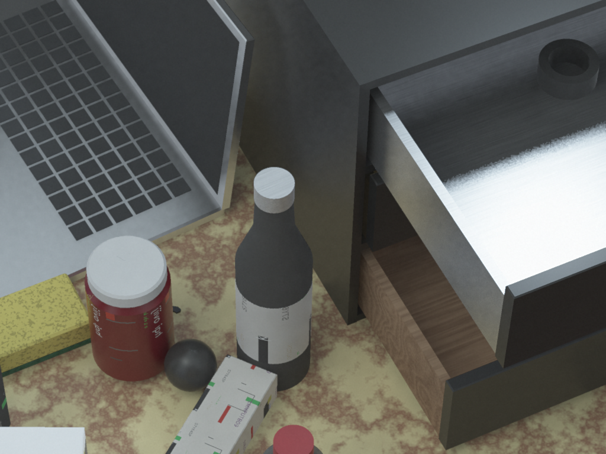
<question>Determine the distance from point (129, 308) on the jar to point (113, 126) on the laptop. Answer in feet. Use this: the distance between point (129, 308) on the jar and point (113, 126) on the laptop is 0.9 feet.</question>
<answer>0.9 feet.</answer>
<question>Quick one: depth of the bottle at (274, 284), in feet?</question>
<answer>5.1 feet.</answer>
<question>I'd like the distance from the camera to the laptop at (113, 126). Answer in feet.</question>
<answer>6 feet.</answer>
